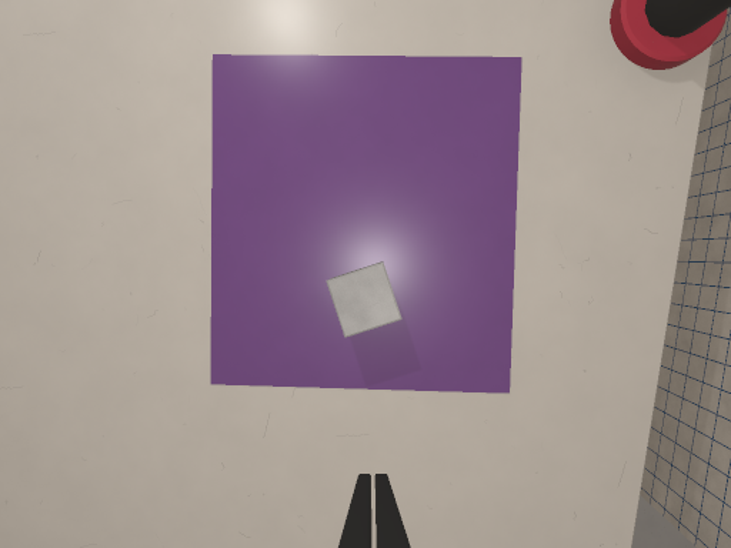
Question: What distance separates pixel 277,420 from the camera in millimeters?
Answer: 431 mm

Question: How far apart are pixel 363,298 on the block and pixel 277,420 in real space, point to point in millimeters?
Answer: 156 mm

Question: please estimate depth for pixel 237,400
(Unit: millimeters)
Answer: 432 mm

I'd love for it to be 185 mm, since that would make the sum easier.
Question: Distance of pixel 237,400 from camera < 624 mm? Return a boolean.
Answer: True

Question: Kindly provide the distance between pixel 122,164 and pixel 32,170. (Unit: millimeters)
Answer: 87 mm

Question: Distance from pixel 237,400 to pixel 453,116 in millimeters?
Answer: 334 mm

